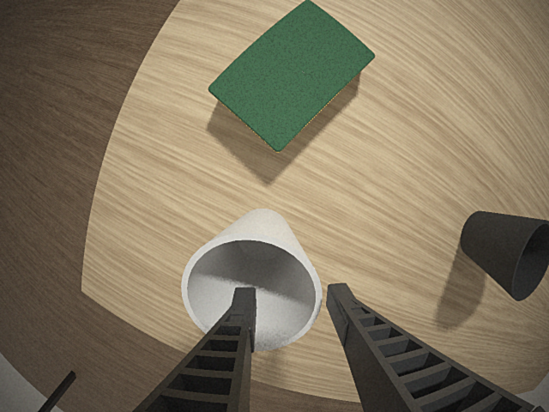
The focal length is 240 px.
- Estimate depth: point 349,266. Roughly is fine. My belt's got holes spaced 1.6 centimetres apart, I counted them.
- Estimated at 20 centimetres.
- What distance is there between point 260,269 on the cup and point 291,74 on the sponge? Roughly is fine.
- It comes to 14 centimetres.
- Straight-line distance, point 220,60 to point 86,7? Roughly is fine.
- ~173 centimetres
